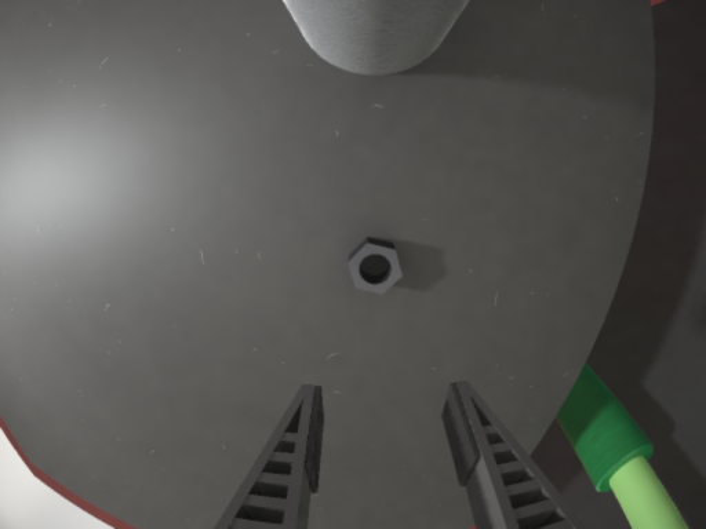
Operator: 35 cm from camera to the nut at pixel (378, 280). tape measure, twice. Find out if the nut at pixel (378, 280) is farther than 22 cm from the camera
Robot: Yep
